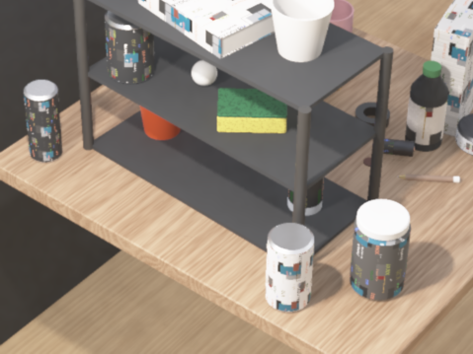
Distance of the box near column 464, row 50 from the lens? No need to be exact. 7 feet
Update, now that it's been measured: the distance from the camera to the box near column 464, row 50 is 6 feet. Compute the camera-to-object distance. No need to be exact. 6 feet
